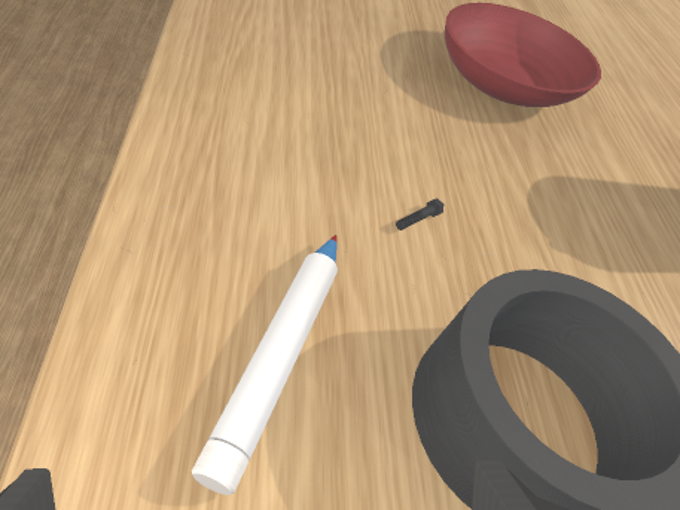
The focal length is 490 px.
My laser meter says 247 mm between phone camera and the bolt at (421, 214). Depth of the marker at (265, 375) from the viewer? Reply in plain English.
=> Seen from the camera, the marker at (265, 375) lies at a depth of 163 mm.
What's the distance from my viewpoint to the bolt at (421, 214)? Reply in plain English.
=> The bolt at (421, 214) has a depth from the camera of 247 mm.
